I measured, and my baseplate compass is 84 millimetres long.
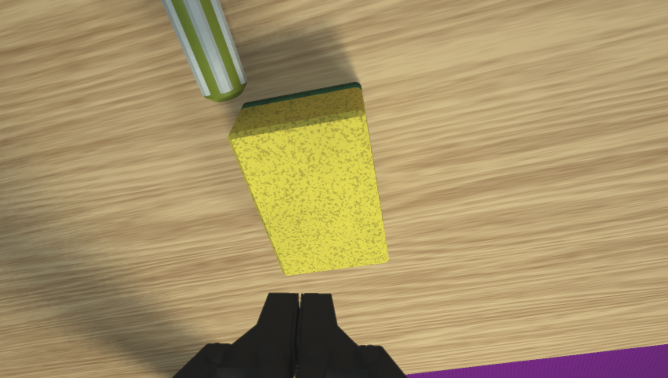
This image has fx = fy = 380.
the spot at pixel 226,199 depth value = 228 millimetres
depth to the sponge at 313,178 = 177 millimetres
